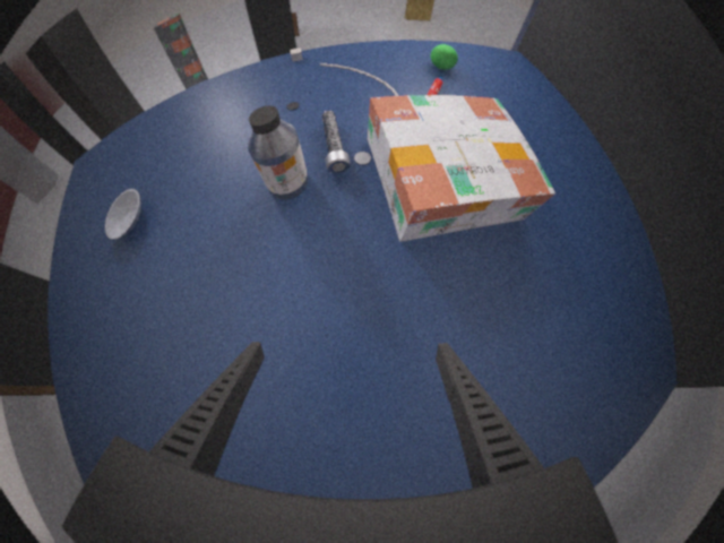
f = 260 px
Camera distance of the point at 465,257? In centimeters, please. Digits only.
30.4
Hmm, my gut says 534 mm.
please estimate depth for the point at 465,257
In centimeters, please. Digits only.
30.4
